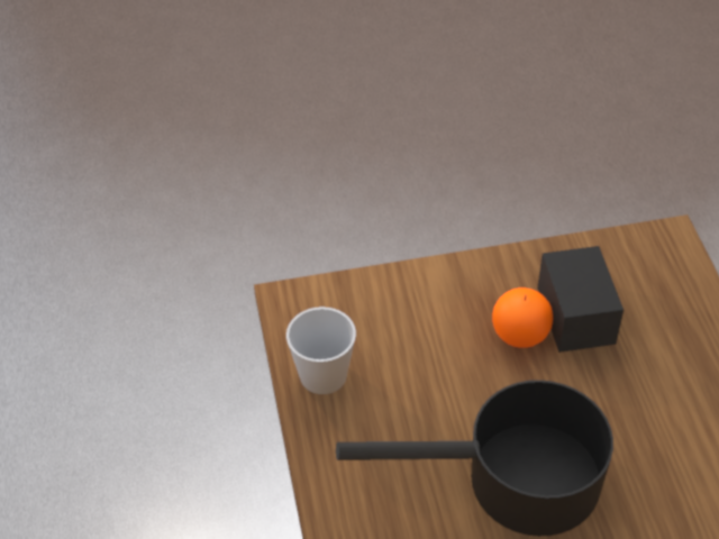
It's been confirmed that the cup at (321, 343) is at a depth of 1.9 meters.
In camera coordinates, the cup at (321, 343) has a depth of 1.9 meters.
